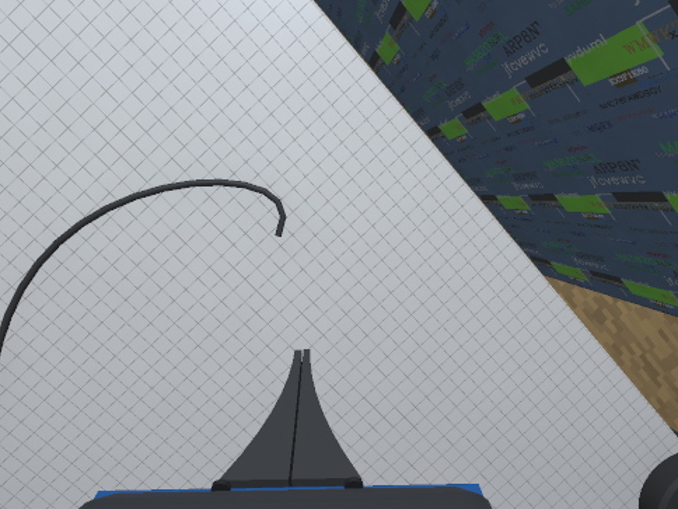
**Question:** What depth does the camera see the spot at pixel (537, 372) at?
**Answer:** 31.8 cm

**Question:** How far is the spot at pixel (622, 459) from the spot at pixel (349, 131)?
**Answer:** 35.8 cm

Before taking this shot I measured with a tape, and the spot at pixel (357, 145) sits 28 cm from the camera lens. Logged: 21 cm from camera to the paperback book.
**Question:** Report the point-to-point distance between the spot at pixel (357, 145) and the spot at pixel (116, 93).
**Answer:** 16.7 cm

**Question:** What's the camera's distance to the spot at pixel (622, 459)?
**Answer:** 34 cm

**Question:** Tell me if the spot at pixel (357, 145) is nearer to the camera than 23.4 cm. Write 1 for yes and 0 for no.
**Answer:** 0

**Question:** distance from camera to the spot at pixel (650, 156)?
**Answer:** 48.3 cm

